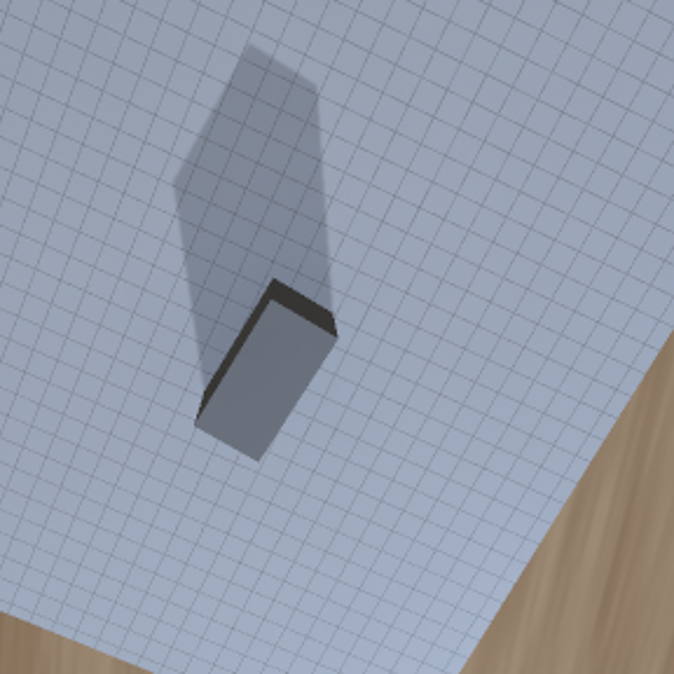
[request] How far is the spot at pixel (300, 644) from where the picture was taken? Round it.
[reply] about 30 centimeters
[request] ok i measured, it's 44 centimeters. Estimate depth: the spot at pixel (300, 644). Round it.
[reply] 44 centimeters
